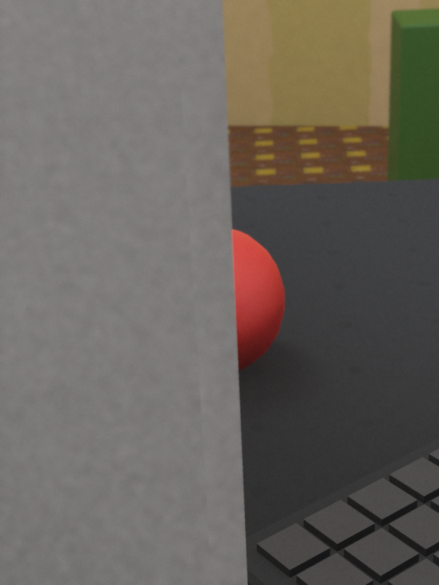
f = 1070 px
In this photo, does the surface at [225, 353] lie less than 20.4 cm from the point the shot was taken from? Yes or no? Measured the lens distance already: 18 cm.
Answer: Yes
